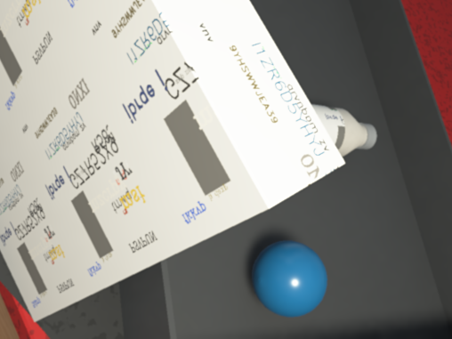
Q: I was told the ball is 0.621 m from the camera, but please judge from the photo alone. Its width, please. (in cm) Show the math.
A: Distance ≈ 50.7 cm
Edges: (252, 278), (326, 278)
Size in the image = 326 − 252 = 74 px
Focal length ≈ 580 px
True size = distance × size in the image ÷ focal length = 50.7 × 74 ÷ 580 = 6.5 cm
